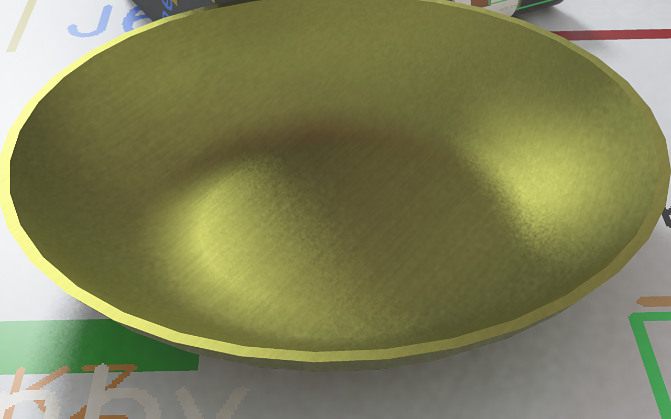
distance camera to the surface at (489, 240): 31.8 cm.
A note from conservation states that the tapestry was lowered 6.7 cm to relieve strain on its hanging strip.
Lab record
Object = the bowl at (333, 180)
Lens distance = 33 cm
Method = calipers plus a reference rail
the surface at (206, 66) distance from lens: 35.3 cm.
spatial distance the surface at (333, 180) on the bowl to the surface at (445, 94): 4.7 cm.
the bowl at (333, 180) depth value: 33 cm.
